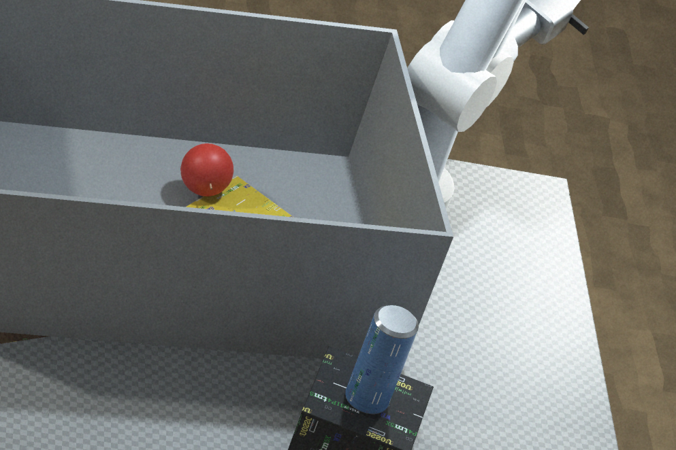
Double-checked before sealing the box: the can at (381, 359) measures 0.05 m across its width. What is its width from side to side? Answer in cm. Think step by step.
Actual size = 5.0 cm (from the question)
No estimate is needed, so the answer is 5.0 cm.
